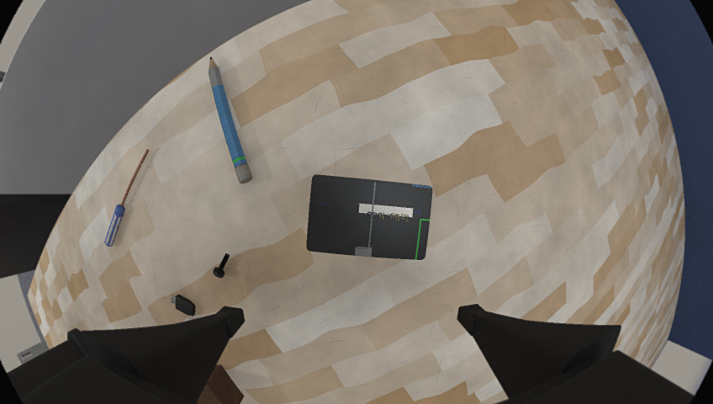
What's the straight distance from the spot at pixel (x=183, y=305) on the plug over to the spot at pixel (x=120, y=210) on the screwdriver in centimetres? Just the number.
11.1
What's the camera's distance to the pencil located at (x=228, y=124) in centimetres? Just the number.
15.4
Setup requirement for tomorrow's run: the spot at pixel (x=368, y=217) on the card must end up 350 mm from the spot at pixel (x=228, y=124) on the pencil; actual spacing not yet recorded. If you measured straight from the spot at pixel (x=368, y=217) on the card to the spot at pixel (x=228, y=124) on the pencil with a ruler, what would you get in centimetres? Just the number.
12.3
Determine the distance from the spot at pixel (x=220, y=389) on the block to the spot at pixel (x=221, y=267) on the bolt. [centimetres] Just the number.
11.9
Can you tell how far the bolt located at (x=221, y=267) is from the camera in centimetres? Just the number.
15.9
